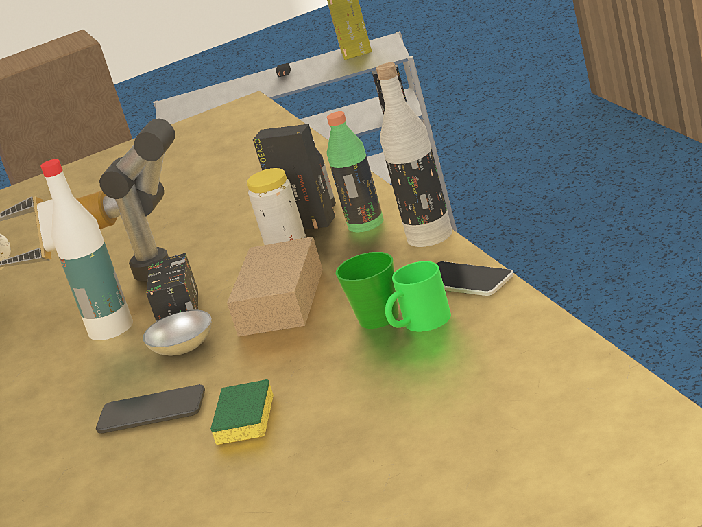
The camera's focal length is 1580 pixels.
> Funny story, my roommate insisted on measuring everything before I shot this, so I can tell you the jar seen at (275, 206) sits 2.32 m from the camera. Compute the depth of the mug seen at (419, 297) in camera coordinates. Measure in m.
2.03
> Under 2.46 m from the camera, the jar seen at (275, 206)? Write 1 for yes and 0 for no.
1
